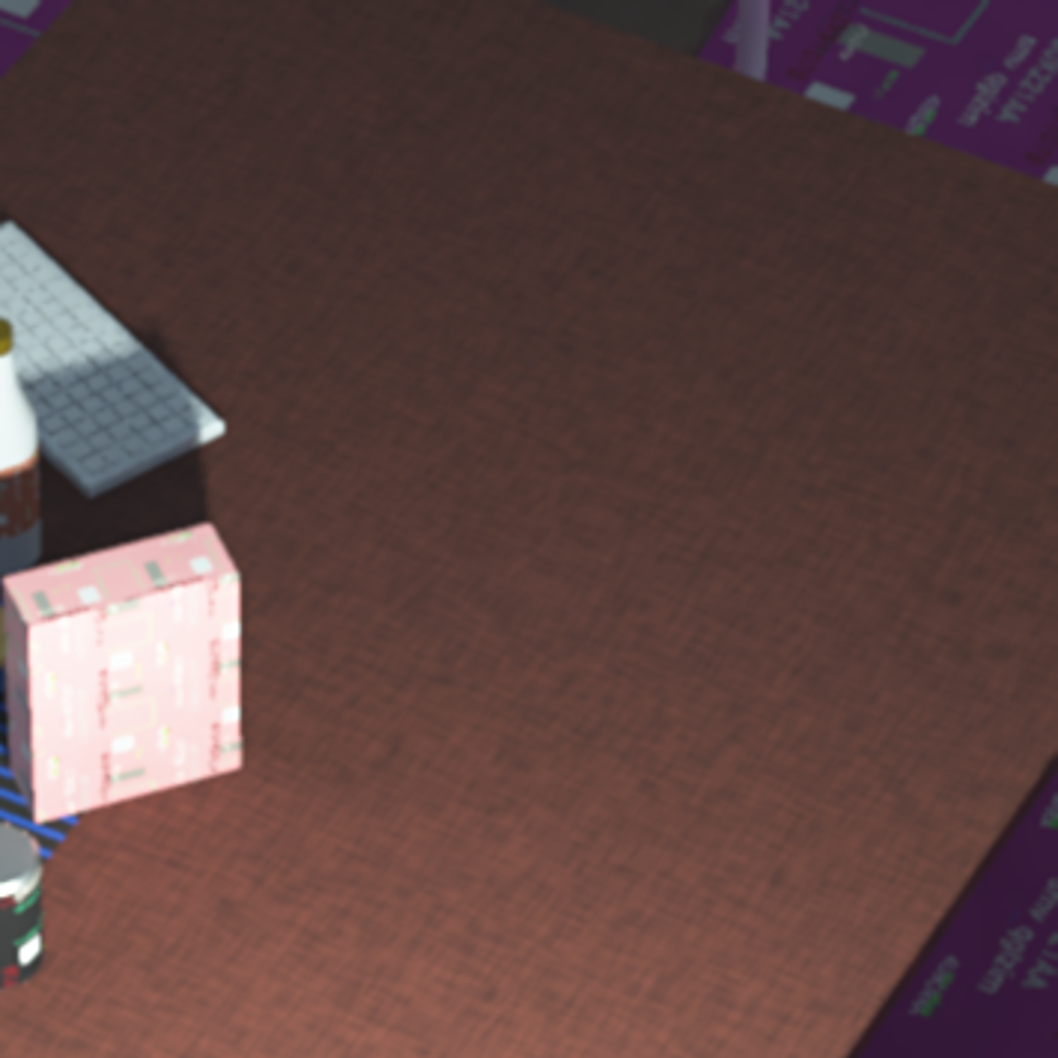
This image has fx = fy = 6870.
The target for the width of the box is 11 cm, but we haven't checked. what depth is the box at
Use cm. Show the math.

Physical size ≈ 17.5 cm
Edges: (9, 703), (237, 642)
Size in the image = √((237 - 9)² + (703 - 642)²) = 236 px
Depth = focal length · physical size / size in the image = 6870 · 17.5 / 236 = 509.4 cm
